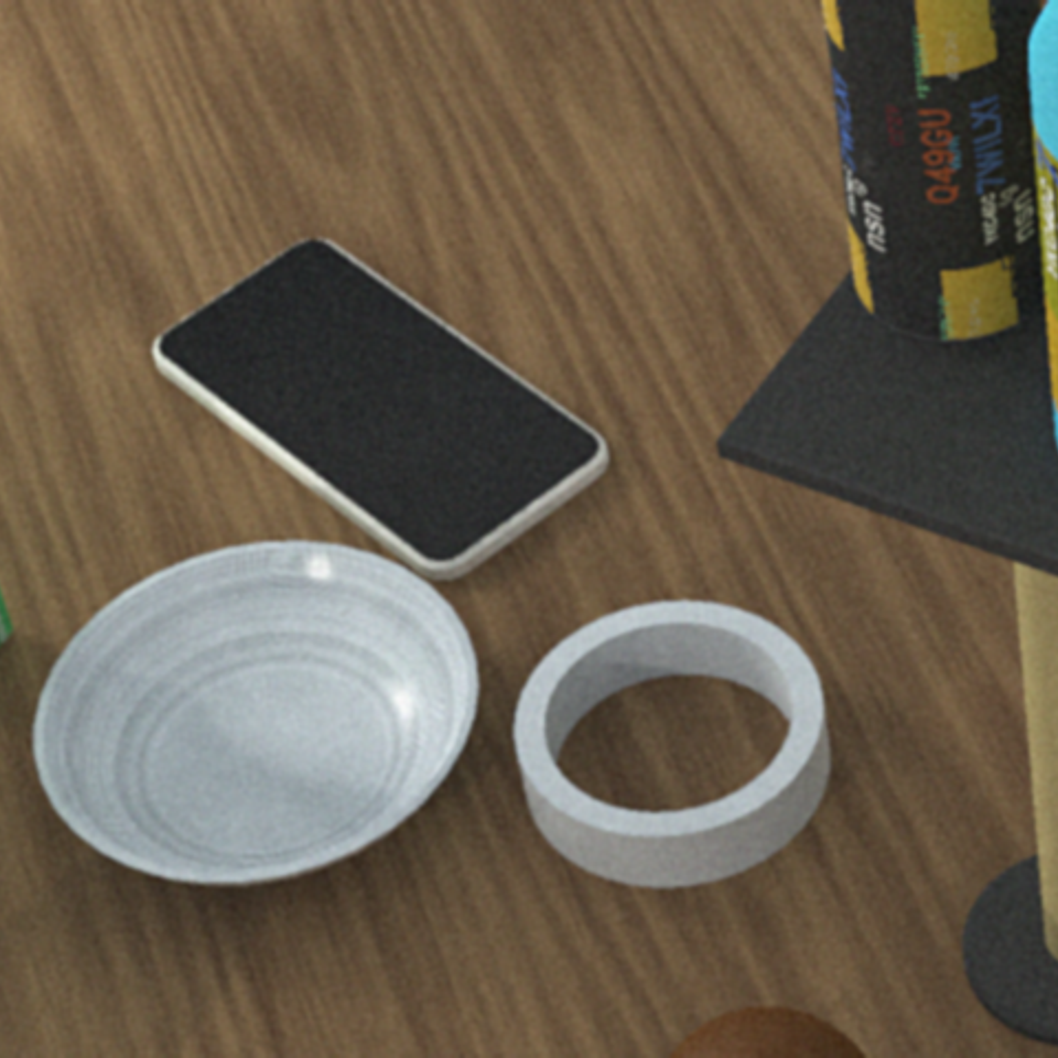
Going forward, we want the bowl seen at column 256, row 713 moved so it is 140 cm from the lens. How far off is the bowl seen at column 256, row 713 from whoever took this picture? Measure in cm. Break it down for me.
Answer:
Actual span ≈ 13.7 cm
Endpoints: (44, 784), (469, 642)
Span in pixels = √((469 - 44)² + (784 - 642)²) = 448 px
Focal length ≈ 4410 px
Distance from the camera = focal length × actual span / span in pixels = 4410 × 13.7 / 448 = 134.9 cm
